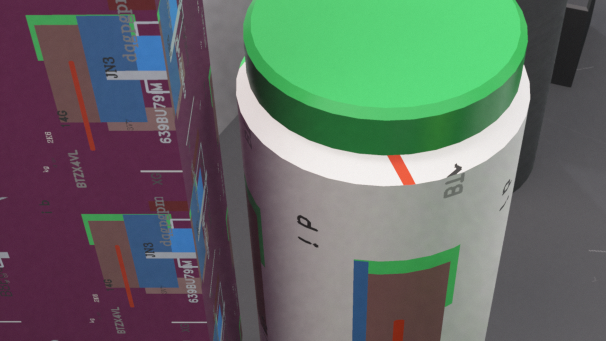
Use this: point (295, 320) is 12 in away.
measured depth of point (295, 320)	12 in
